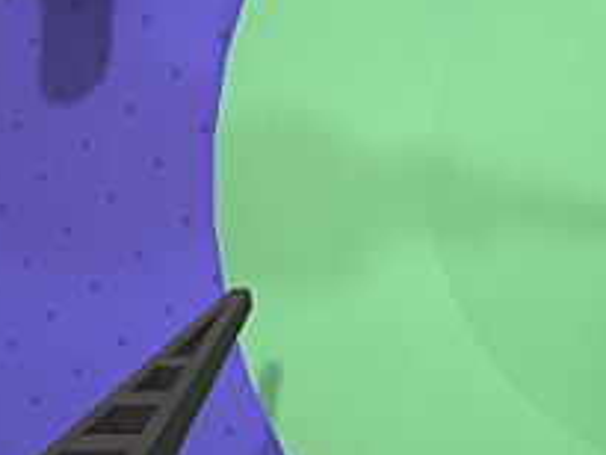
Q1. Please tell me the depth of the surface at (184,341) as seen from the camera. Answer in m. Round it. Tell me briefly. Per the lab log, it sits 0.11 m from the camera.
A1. 0.11 m, as you mentioned.

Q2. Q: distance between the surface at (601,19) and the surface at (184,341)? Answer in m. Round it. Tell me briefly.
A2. I get 0.1 m.

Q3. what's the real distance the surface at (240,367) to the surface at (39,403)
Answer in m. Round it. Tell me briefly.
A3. Straight line: 0.07 m.

